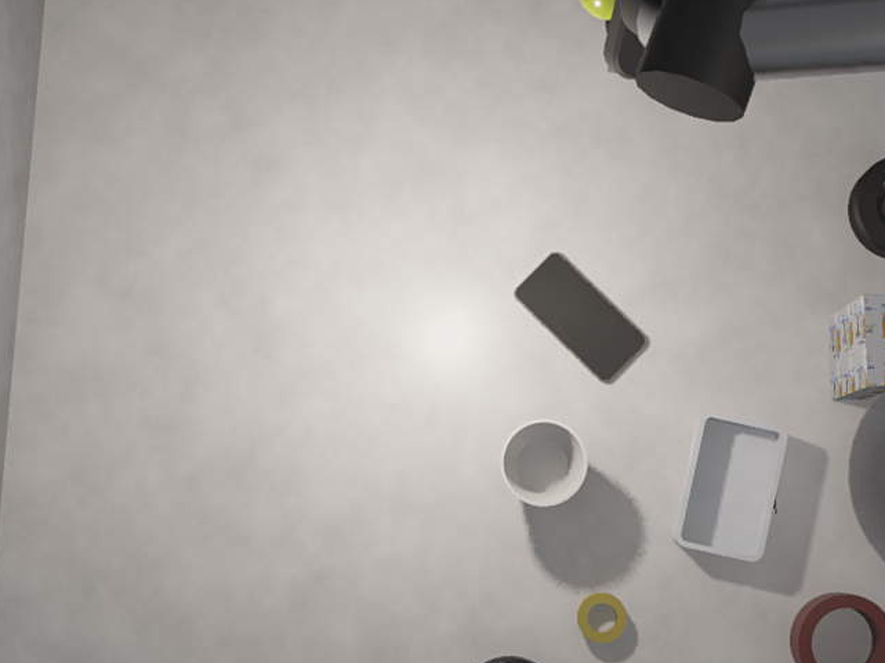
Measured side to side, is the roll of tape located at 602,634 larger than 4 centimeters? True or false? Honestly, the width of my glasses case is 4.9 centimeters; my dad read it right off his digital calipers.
True.
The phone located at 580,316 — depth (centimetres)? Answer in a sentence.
Seen from the camera, the phone located at 580,316 lies at a depth of 160 centimeters.
